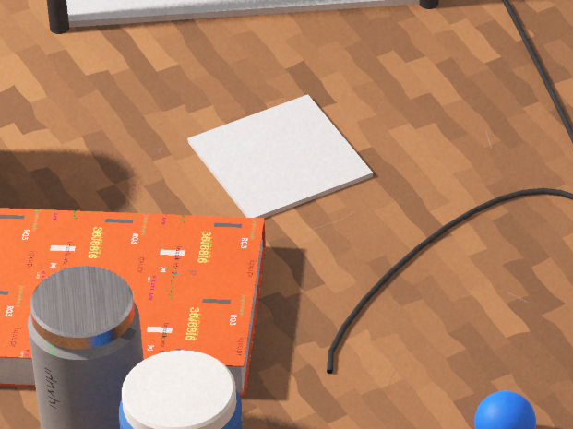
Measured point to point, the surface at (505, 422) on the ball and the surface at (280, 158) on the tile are 35 cm apart.
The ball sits 228 cm from the camera.
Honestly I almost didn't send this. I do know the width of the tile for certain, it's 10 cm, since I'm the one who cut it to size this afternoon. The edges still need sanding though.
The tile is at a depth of 244 cm.
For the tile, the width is 10 cm.
